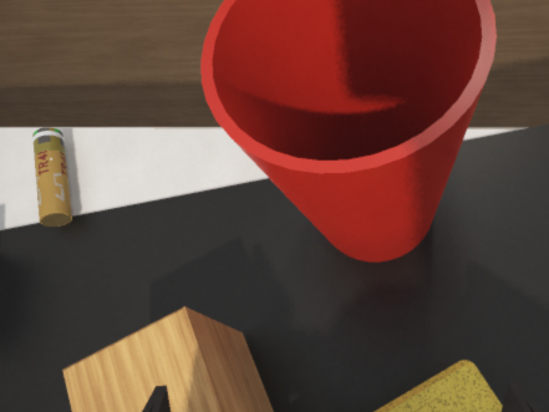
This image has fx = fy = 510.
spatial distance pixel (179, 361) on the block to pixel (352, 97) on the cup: 10.8 cm
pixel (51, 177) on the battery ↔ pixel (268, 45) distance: 14.9 cm
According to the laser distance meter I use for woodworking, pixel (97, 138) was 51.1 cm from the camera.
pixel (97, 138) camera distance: 51.1 cm
